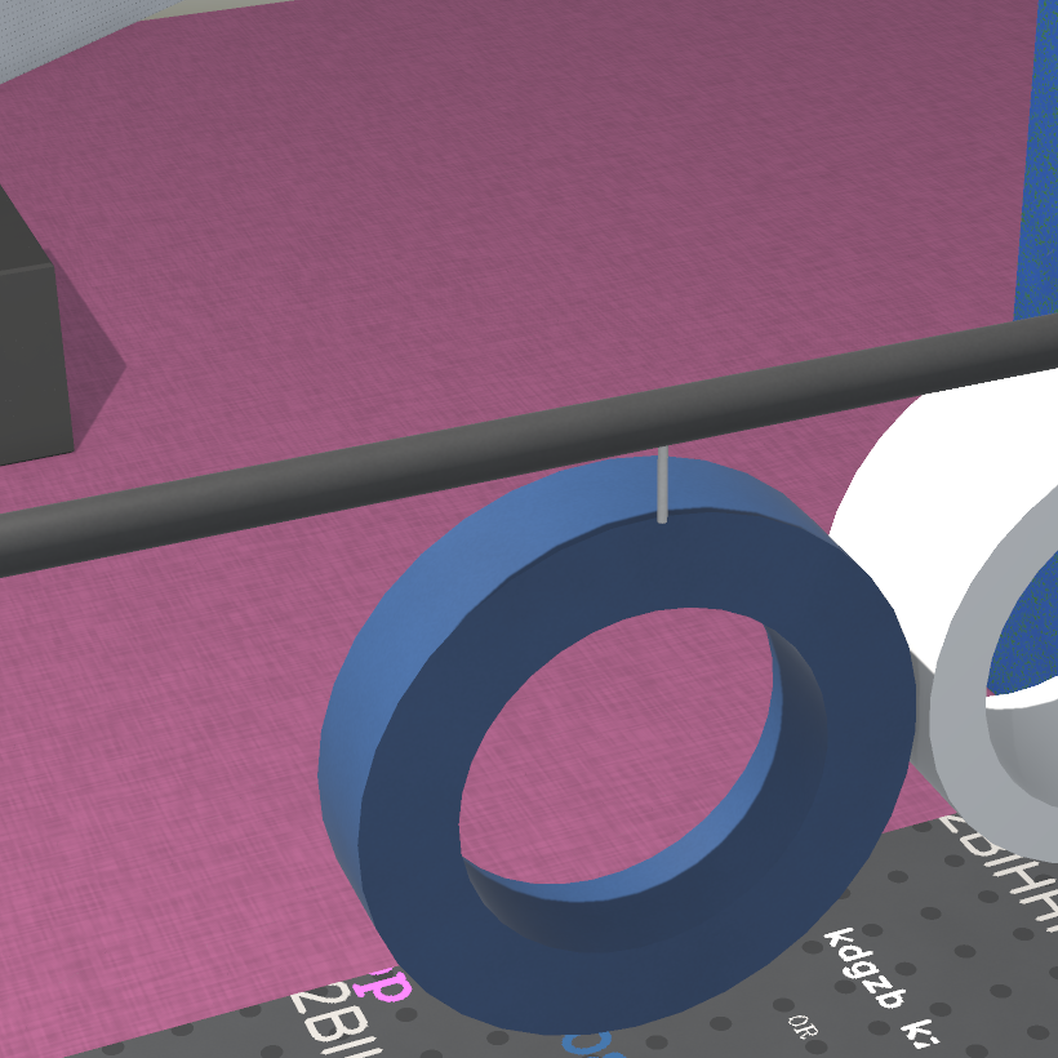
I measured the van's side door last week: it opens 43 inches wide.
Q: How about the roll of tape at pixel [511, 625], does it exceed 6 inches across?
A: no
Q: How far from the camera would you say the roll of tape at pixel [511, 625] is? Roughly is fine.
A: 19 inches
